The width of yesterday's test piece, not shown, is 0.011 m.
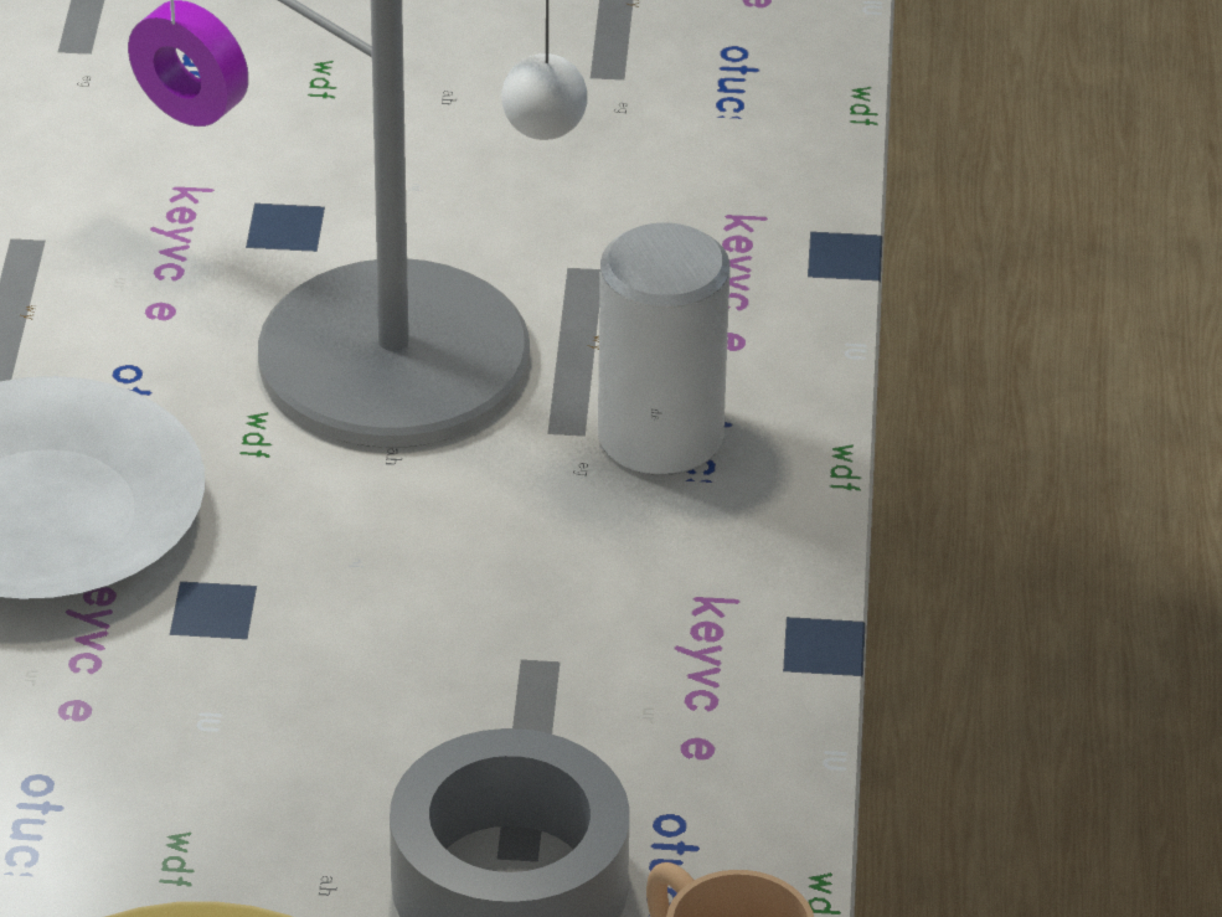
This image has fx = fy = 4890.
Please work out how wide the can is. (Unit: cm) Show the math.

Depth ≈ 249.9 cm
Edges: (600, 346), (726, 351)
Size in the image = sqrt((726 - 600)^2 + (351 - 346)^2) = 126 px
Physical size = depth * size in the image / focal length = 249.9 * 126 / 4890 = 6.4 cm
